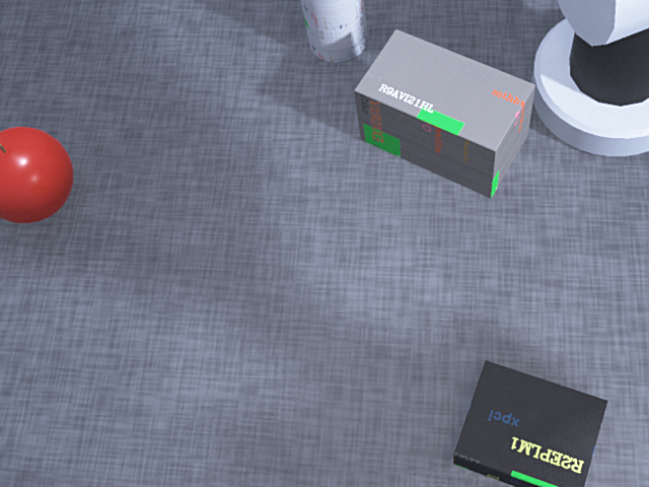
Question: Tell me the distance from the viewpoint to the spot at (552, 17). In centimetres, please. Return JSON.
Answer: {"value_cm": 82}

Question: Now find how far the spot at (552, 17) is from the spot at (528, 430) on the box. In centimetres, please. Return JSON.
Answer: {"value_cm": 38.4}

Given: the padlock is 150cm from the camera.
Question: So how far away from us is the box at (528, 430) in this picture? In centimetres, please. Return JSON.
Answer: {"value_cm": 63.2}

